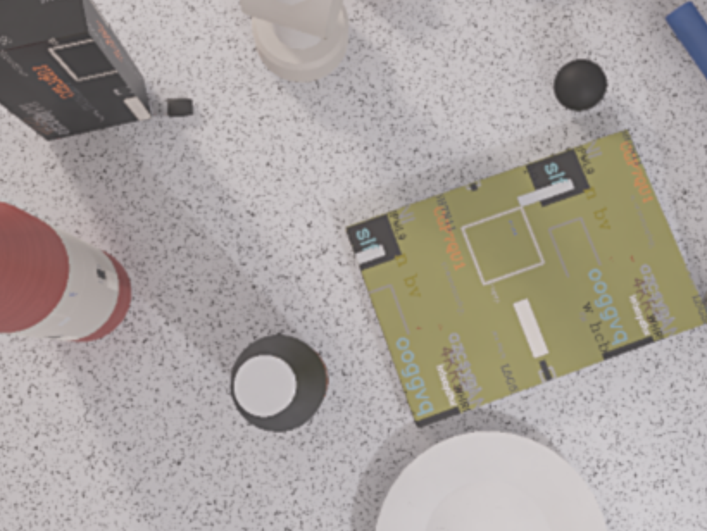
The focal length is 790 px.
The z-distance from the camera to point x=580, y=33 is 27 inches.
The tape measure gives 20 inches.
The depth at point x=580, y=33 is 20 inches.
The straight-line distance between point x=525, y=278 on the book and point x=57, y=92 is 11 inches.
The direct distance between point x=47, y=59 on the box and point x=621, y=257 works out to 13 inches.
